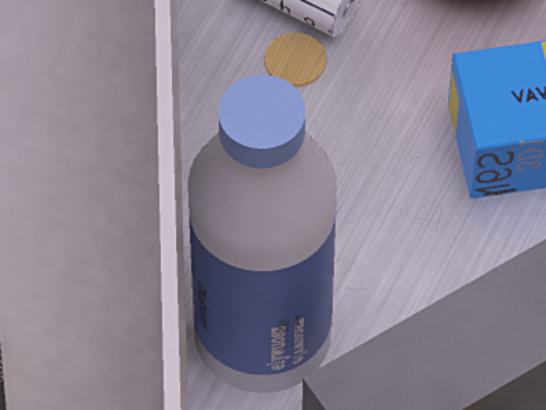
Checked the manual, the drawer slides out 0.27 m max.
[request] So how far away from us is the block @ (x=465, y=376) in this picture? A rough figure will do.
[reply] 1.12 m
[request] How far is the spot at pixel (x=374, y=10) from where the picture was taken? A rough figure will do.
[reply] 1.27 m
